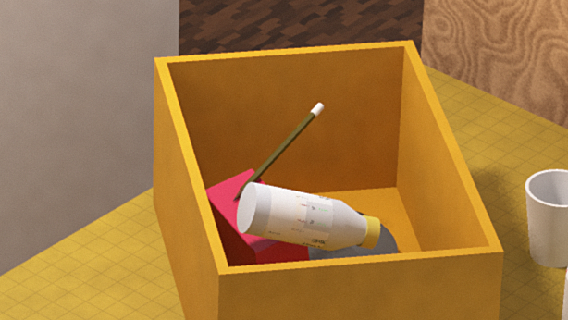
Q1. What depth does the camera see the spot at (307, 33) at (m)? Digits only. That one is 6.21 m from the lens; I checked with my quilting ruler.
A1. 6.21

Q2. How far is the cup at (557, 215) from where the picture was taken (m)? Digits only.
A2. 3.89

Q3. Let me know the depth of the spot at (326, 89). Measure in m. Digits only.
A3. 3.98

